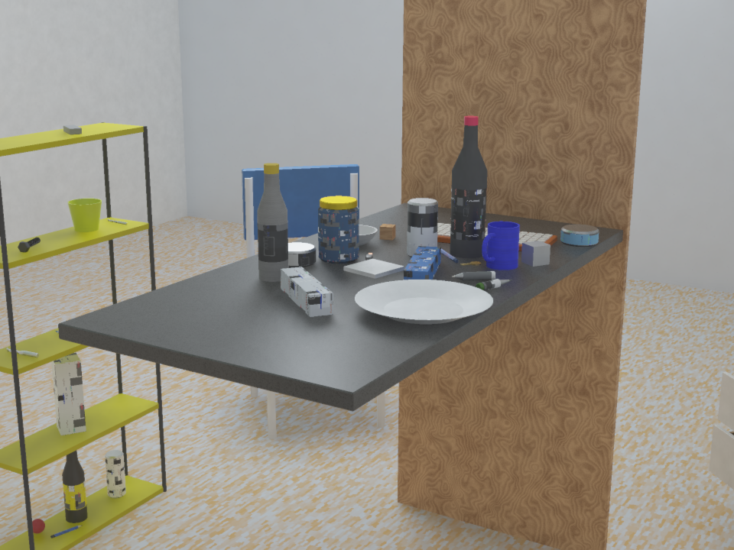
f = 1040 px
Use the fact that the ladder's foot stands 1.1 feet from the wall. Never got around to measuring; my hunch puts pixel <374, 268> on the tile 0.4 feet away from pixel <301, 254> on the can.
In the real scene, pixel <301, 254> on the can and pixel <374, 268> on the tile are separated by 0.5 feet, point to point.
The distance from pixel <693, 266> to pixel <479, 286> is 11.6 feet.
